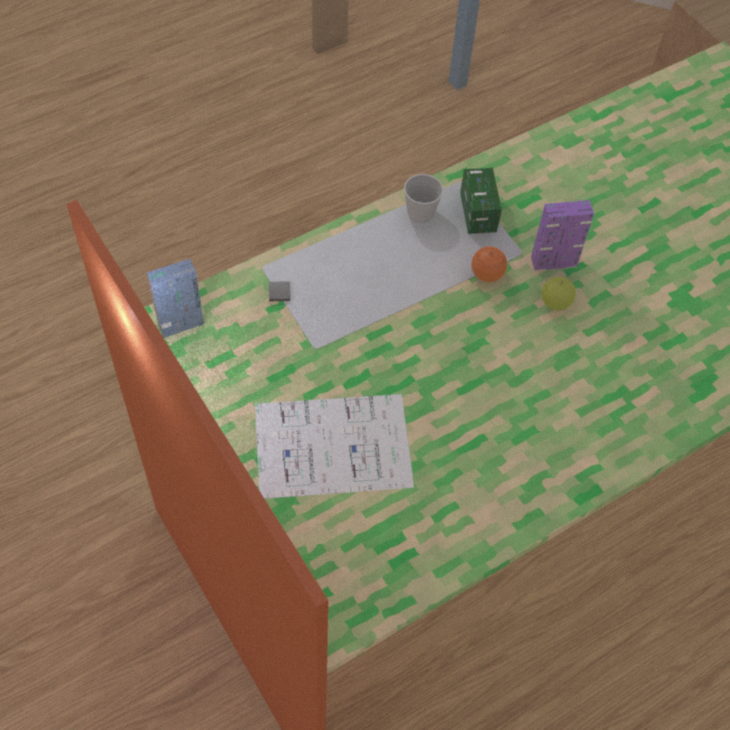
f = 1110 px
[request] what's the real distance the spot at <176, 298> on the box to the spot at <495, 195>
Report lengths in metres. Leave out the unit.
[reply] 0.74
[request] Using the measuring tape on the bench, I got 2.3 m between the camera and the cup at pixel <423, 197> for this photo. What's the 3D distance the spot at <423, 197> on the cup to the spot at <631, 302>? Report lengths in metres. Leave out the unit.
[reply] 0.48
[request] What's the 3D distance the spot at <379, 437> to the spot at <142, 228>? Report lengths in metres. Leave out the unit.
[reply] 1.59
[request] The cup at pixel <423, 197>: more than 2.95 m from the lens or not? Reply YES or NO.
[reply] NO.
